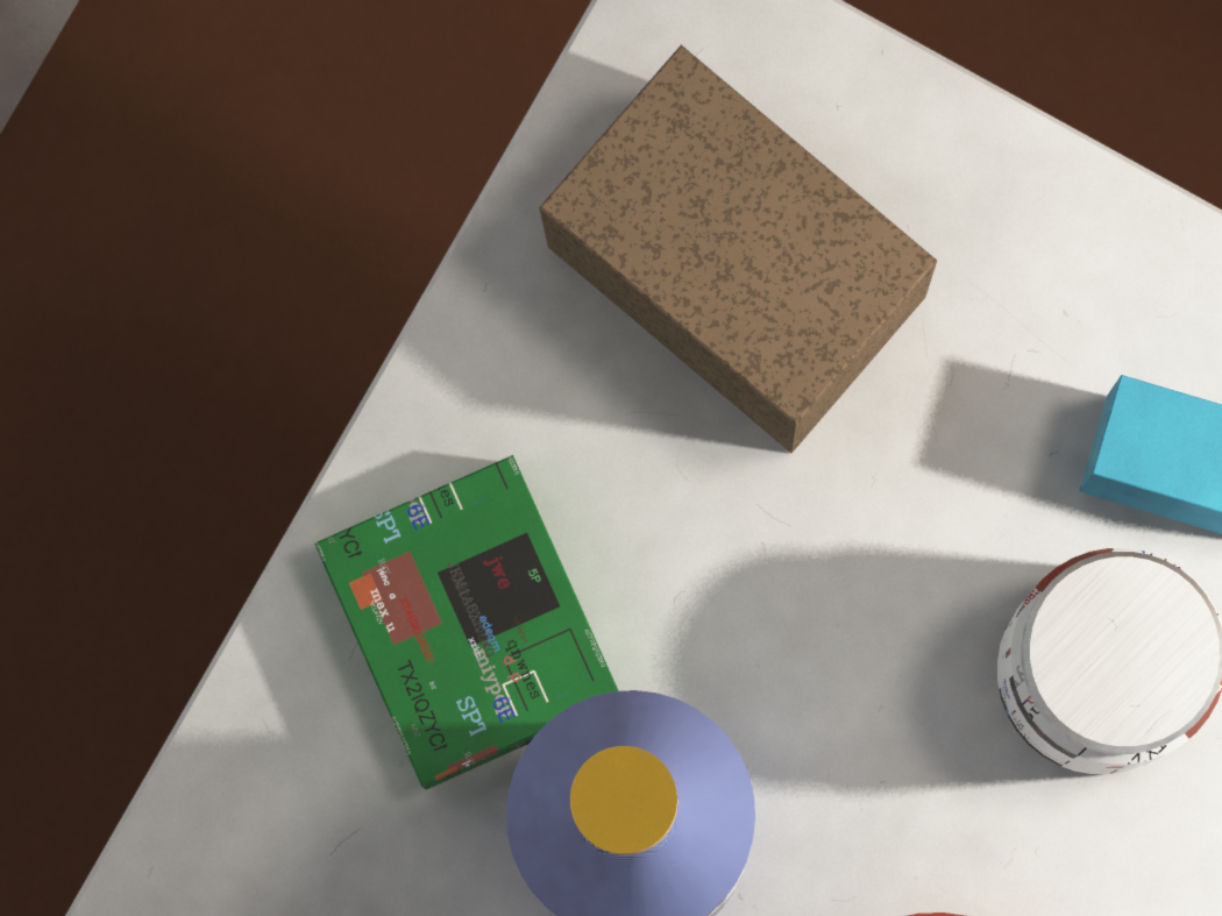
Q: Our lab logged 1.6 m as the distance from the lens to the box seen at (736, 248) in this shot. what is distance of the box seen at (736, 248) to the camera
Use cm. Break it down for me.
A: Depth = 160.0 cm (from the question)
Answer: 160.0 cm
